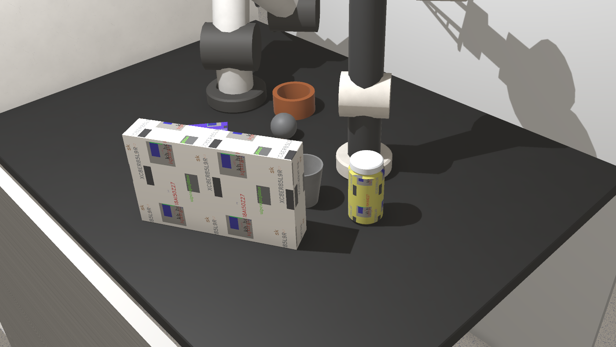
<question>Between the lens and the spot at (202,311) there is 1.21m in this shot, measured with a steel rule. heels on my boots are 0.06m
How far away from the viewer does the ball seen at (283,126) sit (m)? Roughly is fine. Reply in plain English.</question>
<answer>Depth: 1.65m.</answer>
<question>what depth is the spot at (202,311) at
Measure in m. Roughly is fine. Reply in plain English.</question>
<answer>It's 1.21m.</answer>
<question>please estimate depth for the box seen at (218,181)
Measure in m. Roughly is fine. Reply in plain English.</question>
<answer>That's 1.3m.</answer>
